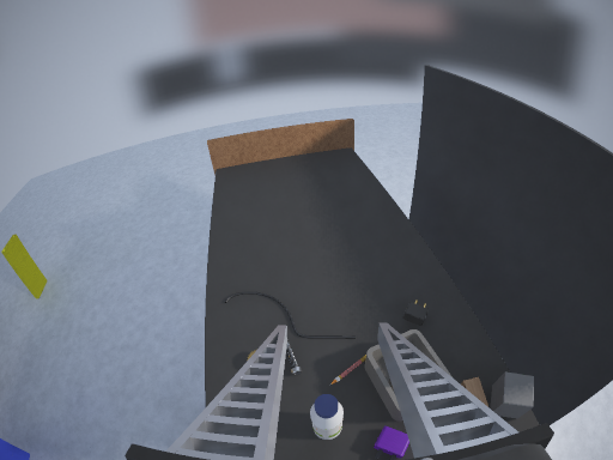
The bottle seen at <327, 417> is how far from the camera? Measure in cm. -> 33.2 cm
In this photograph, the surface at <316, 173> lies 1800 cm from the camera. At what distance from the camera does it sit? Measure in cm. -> I think there's been a mix-up: it looks like 102.4 cm, not 1800 cm.
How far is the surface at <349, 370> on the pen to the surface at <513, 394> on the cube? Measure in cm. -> 27.4 cm
